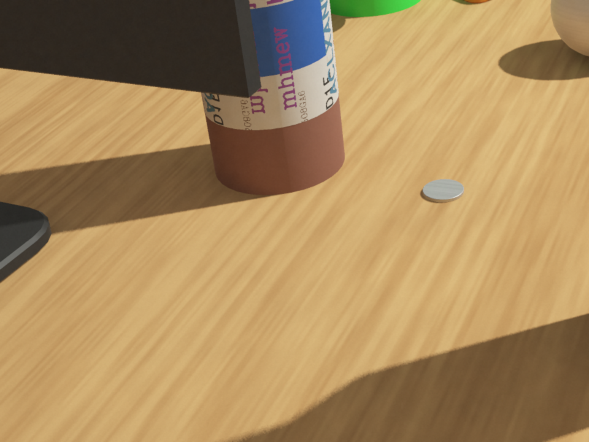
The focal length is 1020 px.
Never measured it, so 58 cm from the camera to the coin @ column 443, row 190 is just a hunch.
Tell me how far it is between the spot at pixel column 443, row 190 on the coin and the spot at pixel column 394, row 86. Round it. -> approximately 15 cm
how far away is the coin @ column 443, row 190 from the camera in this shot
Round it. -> approximately 54 cm
